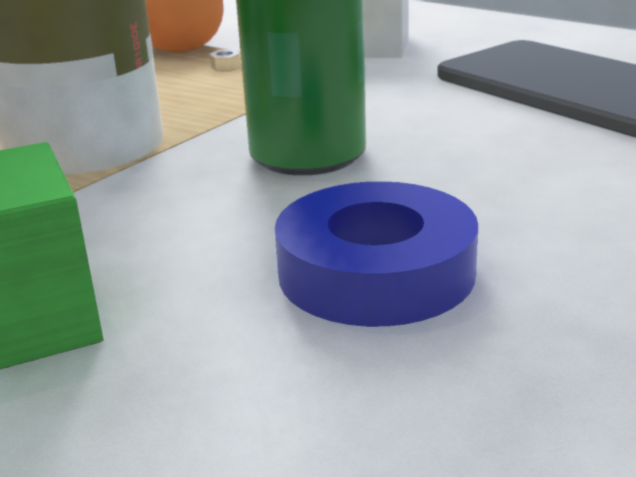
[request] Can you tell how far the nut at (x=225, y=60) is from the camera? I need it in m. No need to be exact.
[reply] 0.51 metres
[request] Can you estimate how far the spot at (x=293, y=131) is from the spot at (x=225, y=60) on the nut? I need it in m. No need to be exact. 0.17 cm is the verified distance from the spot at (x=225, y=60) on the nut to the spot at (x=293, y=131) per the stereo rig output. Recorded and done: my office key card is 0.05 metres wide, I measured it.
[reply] About 0.17 metres, going by the photo. Is 0.17 cm a typo?
